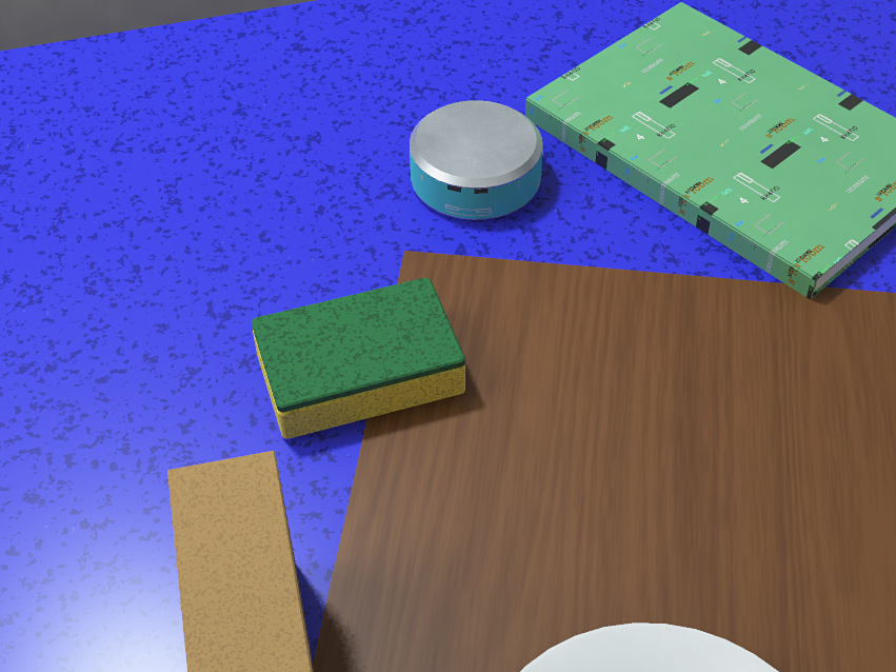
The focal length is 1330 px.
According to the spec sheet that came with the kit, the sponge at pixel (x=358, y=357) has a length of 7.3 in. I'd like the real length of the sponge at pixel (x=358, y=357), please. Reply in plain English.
7.3 in end to end.
